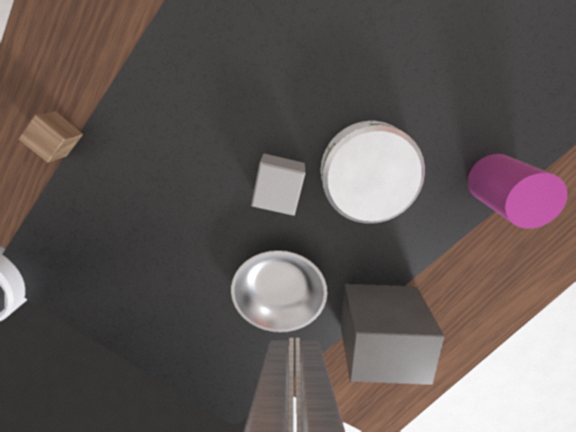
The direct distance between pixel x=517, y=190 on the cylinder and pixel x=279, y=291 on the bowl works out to 23.4 centimeters.
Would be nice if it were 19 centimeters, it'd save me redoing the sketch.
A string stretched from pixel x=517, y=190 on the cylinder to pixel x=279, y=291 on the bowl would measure 23.4 centimeters.
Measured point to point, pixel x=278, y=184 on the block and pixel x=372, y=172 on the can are 7.8 centimeters apart.
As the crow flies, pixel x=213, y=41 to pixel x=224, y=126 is 6.8 centimeters.
